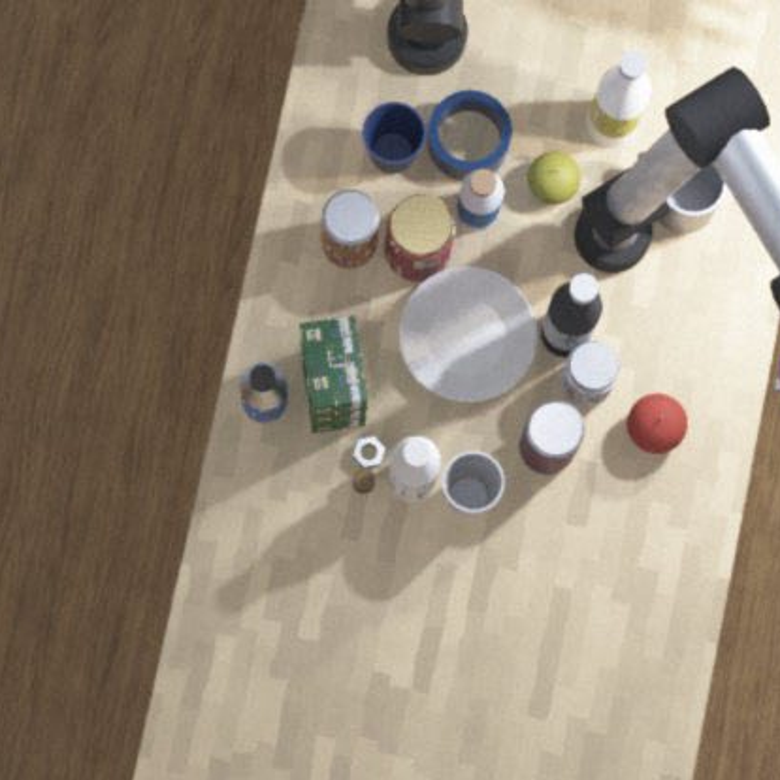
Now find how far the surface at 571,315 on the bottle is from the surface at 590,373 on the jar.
About 0.09m apart.
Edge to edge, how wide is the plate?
Close to 0.16m.
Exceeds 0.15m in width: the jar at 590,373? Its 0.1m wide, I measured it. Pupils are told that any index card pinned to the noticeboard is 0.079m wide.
no
